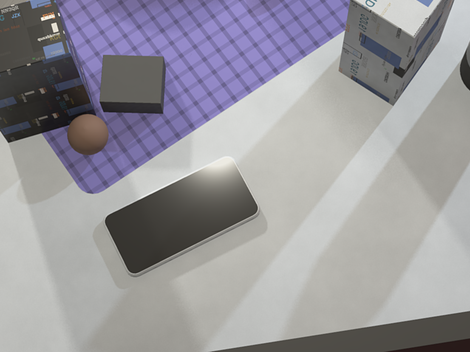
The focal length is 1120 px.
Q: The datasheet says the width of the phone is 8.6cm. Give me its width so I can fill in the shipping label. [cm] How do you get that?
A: True size = 8.6 cm, as given
So the width is 8.6 cm.
